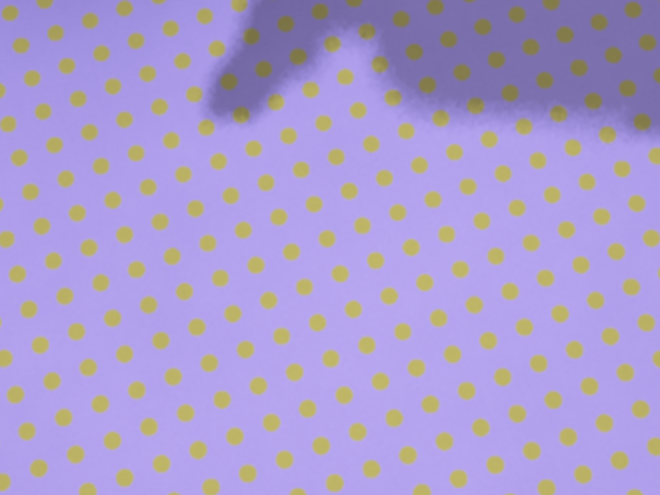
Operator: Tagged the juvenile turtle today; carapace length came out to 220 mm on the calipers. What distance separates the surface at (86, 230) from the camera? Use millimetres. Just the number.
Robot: 179
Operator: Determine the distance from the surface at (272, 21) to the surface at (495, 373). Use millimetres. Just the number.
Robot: 92
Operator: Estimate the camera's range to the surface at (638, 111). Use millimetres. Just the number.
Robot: 177
